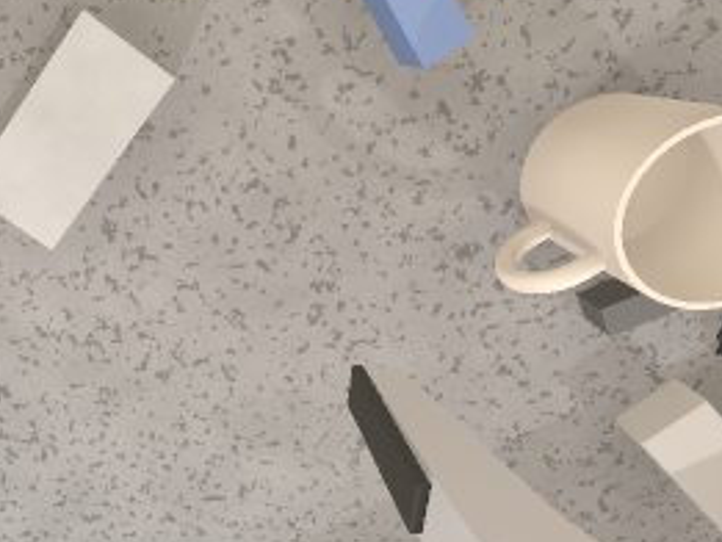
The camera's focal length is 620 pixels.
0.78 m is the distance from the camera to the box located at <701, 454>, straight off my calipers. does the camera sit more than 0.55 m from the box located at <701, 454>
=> yes
